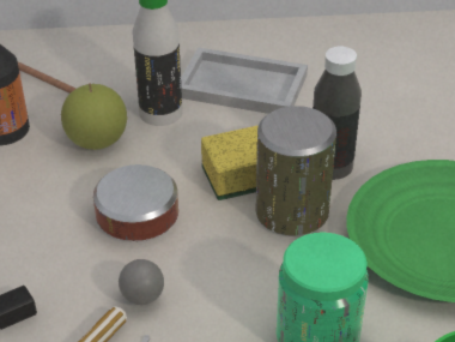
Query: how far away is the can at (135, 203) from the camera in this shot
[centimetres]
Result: Around 97.5 centimeters.
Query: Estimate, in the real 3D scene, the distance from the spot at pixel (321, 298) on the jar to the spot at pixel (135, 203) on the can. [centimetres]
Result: Just about 24.9 centimeters.
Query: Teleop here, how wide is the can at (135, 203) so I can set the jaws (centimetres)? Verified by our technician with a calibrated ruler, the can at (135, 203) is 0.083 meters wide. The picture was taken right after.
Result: No need to estimate: it's 8.3 centimeters.
